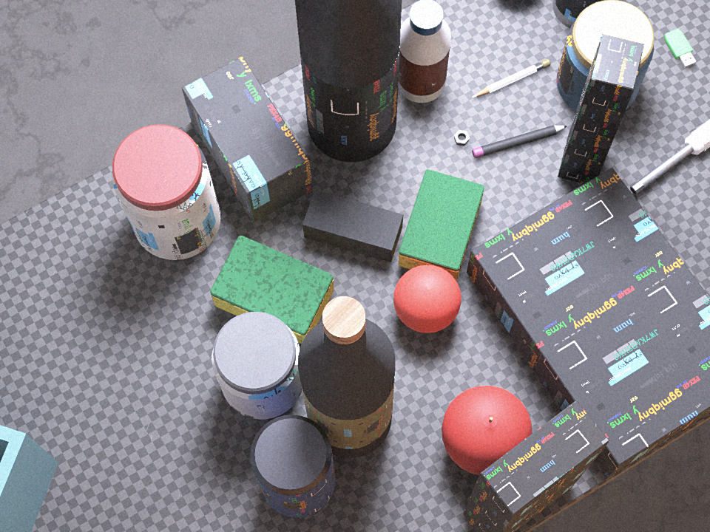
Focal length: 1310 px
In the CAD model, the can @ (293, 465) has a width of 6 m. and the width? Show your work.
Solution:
6 m can't be right, so I'll go by the picture.
Depth ≈ 105.5 cm
Edges: (256, 475), (332, 456)
Size in the image = √((332 − 256)² + (475 − 456)²) = 78 px
True size = depth × size in the image ÷ focal length = 105.5 × 78 ÷ 1310 = 6.3 cm
